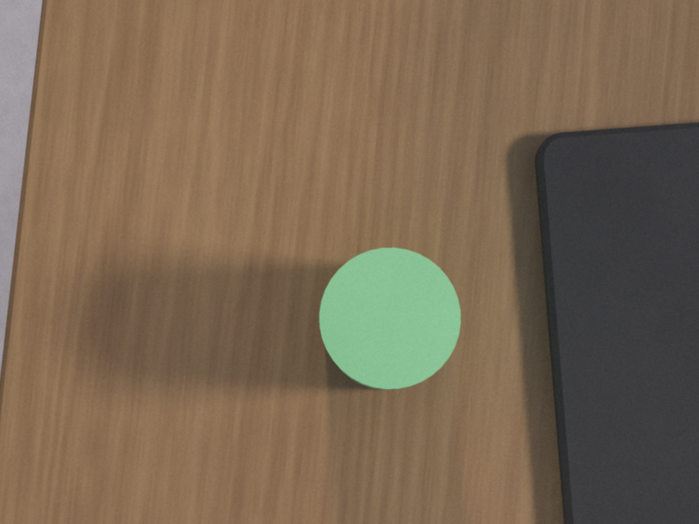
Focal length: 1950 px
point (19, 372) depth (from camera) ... 62.9 cm
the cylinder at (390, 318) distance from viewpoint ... 55.5 cm
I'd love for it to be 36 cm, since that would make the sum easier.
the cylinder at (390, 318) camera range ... 55.5 cm
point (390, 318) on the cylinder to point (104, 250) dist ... 12.1 cm
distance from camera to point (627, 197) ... 62 cm
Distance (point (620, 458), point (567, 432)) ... 1.8 cm
